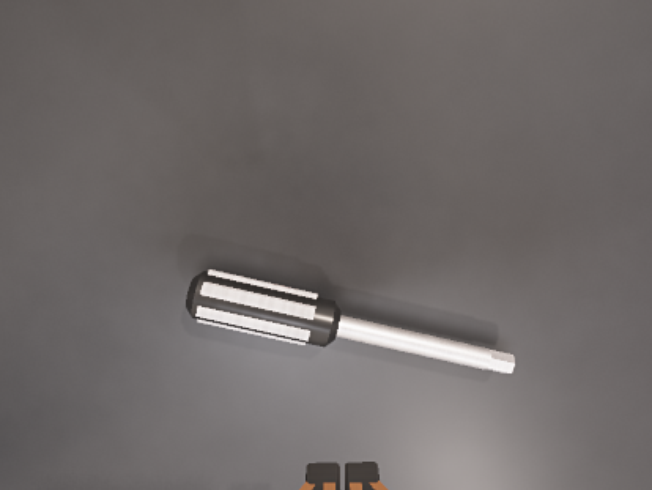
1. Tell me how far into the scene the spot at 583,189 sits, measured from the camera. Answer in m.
0.183 m
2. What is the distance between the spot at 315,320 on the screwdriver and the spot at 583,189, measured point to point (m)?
0.111 m
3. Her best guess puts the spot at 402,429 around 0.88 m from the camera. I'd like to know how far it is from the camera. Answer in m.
0.204 m
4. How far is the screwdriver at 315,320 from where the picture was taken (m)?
0.174 m
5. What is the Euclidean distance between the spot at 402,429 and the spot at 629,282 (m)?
0.108 m
